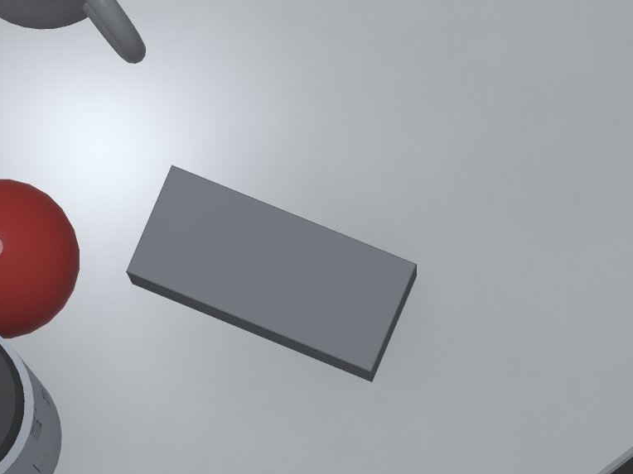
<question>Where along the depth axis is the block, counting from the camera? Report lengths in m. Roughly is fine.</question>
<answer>1.5 m</answer>
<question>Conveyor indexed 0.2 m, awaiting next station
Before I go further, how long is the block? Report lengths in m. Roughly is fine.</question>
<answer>0.1 m</answer>
